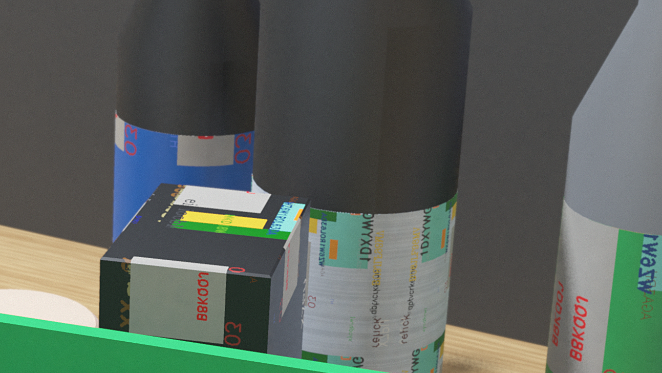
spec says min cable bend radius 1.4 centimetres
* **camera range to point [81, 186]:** 107 centimetres
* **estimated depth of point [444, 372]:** 92.8 centimetres
